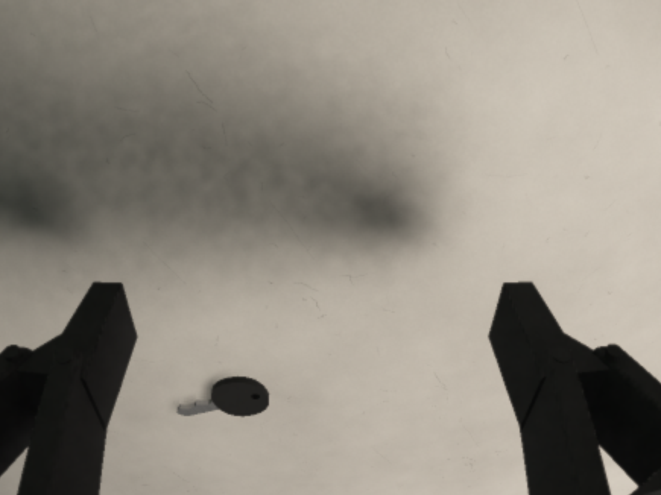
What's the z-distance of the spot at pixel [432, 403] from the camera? 232 mm.
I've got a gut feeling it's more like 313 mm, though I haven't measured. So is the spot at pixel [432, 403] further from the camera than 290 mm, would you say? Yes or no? No.
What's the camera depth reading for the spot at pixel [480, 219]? 171 mm.
